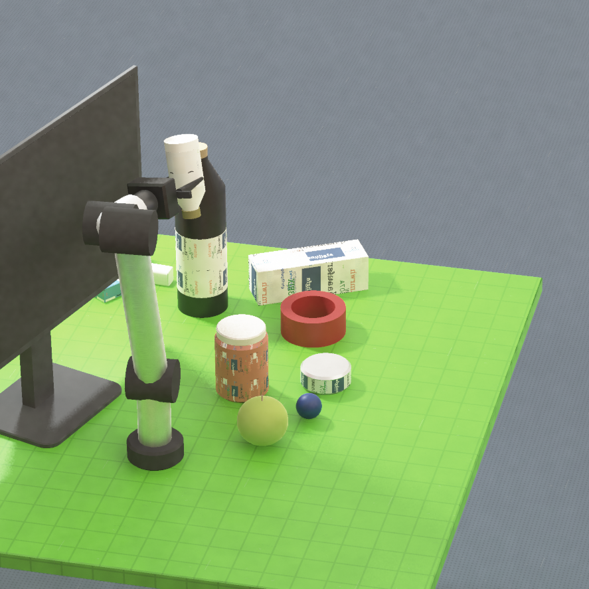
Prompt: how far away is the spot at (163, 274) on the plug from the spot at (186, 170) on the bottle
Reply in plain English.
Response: The straight-line distance between the spot at (186, 170) on the bottle and the spot at (163, 274) on the plug is 0.46 meters.

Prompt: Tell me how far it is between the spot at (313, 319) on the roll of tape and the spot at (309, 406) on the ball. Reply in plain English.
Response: Measured in 3D, the distance from the spot at (313, 319) on the roll of tape to the spot at (309, 406) on the ball is 0.26 meters.

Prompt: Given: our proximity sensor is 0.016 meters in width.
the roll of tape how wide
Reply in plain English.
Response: The width across the roll of tape works out to 0.11 meters.

